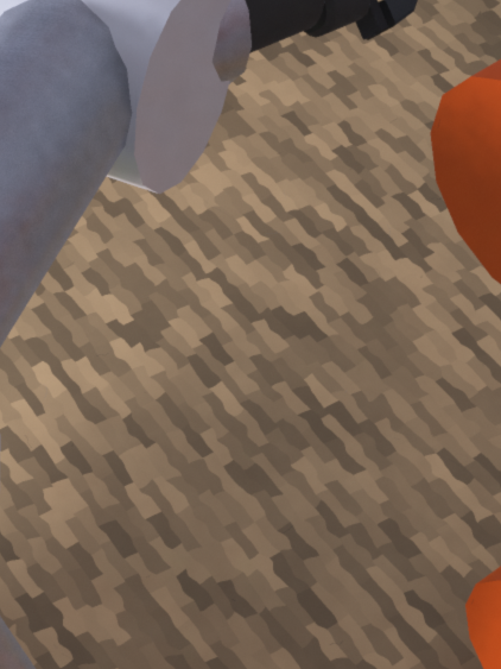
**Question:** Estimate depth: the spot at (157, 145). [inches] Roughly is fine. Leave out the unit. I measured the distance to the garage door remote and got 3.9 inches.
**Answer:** 35

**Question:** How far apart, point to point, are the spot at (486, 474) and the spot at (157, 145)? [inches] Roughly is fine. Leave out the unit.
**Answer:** 18

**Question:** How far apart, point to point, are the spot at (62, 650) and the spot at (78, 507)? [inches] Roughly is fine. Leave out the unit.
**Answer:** 4

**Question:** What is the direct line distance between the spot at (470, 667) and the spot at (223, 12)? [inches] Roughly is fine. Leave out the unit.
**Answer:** 18

